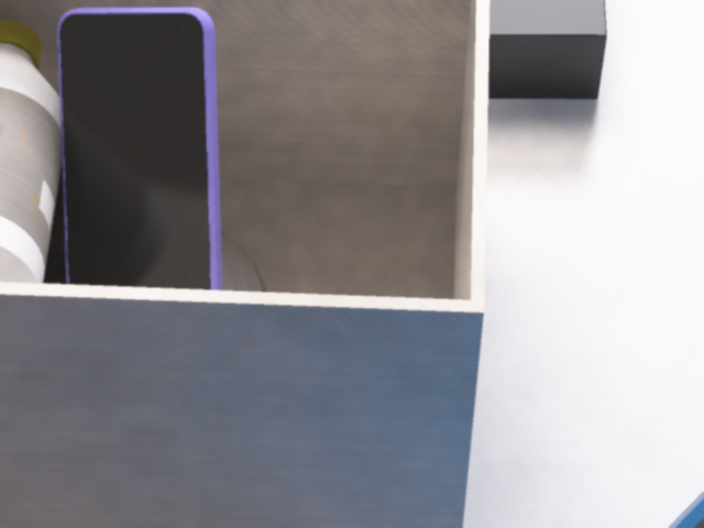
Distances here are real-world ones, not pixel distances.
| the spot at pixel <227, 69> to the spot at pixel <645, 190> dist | 21.4 centimeters. |
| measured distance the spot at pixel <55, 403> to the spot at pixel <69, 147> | 11.4 centimeters. |
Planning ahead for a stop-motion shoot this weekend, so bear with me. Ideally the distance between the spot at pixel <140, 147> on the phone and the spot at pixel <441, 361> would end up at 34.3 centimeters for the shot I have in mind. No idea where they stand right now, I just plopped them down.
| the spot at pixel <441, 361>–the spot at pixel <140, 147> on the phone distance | 16.6 centimeters. |
